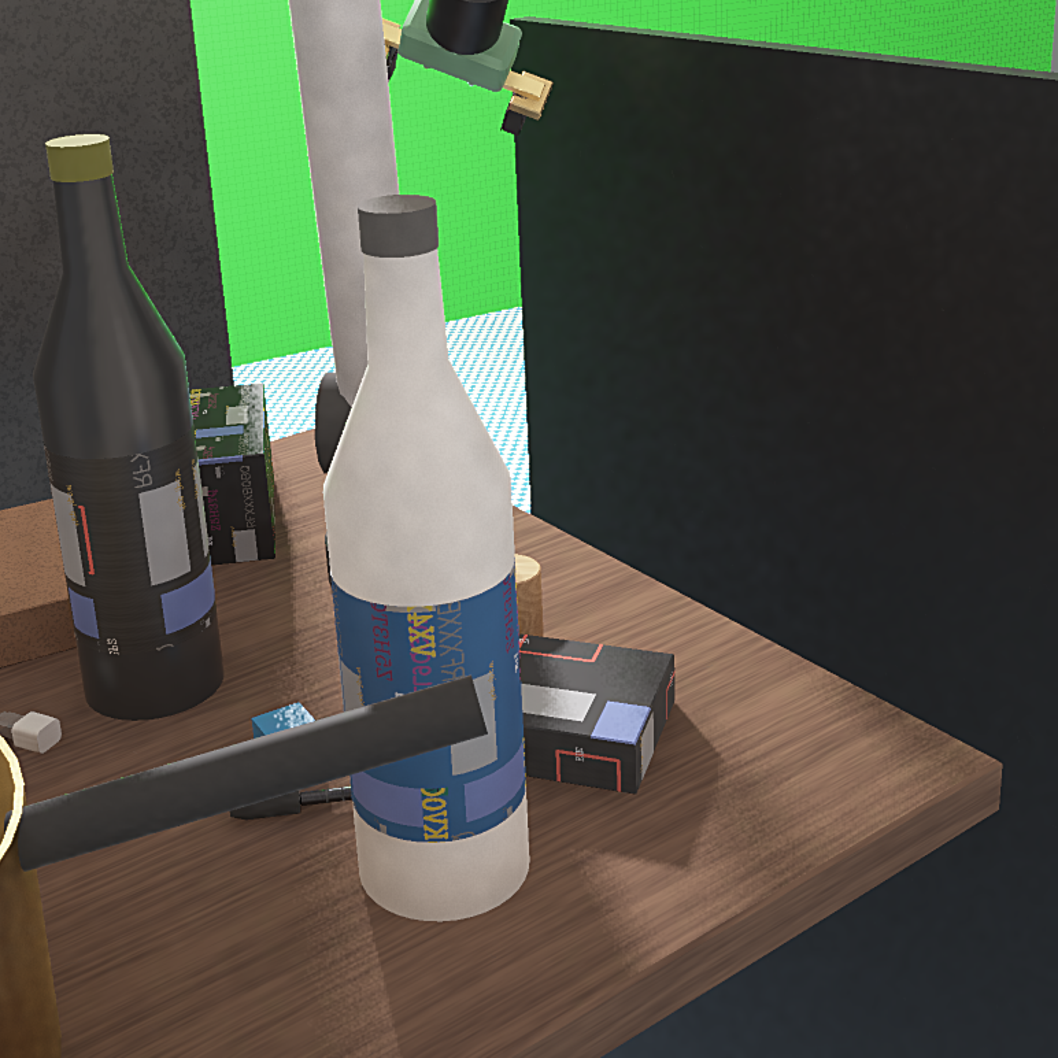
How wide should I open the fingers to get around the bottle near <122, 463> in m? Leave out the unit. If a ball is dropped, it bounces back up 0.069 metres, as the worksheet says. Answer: 0.073
